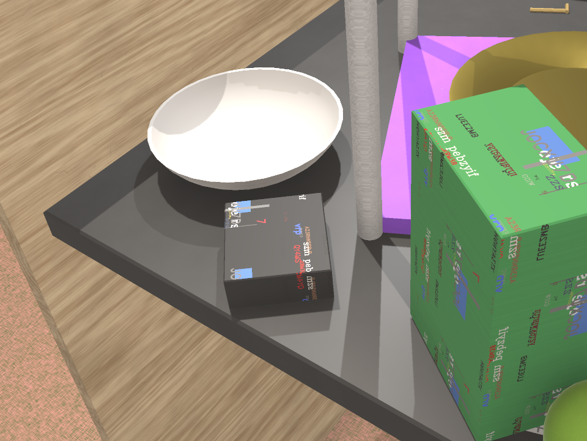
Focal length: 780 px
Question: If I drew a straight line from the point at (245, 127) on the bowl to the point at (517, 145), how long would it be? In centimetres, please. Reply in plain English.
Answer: About 33.8 centimeters, straight-line.

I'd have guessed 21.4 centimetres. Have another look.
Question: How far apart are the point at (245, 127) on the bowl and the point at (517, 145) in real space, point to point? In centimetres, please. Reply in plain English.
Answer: 33.8 centimeters or so.

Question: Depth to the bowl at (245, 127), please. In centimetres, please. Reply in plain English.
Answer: The depth is 66.7 centimeters.

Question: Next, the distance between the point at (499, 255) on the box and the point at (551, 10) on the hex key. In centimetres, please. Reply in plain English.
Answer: I'd say 52 centimeters.

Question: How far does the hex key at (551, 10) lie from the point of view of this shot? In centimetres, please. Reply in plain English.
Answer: It's 76.8 centimeters away.

